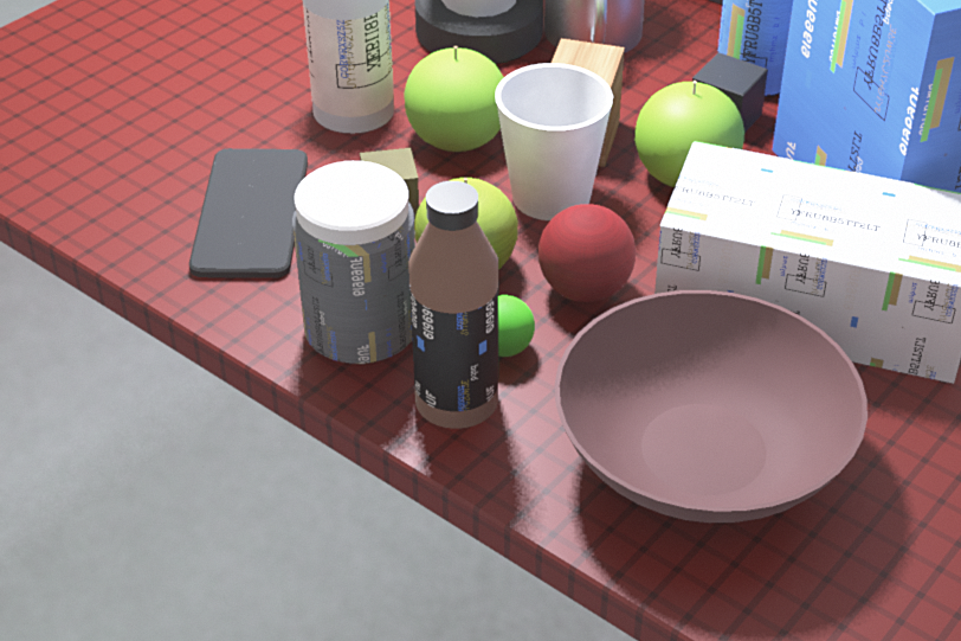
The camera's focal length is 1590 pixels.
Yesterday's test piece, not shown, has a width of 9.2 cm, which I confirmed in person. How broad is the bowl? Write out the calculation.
Depth ≈ 95.9 cm
Opposite edges: (556, 406), (866, 406)
Apparent size = 866 − 556 = 310 px
Real size = depth × apparent size / focal length = 95.9 × 310 / 1590 = 18.7 cm
